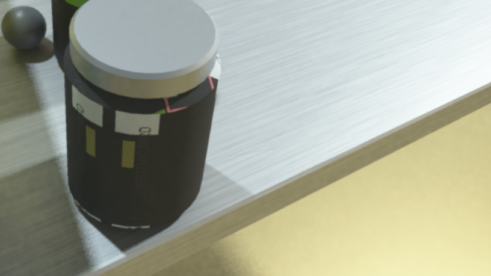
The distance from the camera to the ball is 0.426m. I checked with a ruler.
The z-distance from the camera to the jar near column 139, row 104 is 0.291m.
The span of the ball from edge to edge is 0.028m.
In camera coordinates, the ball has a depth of 0.426m.
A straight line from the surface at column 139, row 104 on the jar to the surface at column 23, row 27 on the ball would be 0.172m long.
